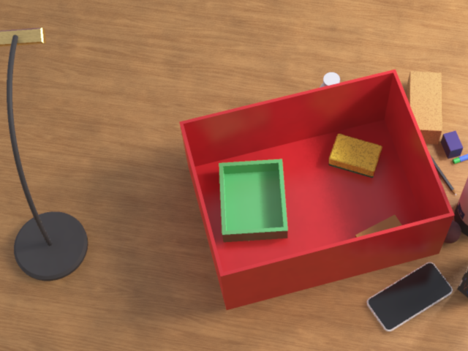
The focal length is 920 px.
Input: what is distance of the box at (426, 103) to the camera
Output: About 1.76 meters
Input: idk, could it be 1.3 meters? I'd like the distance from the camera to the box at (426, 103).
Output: About 1.76 meters
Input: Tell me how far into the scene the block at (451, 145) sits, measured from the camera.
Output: About 1.74 meters
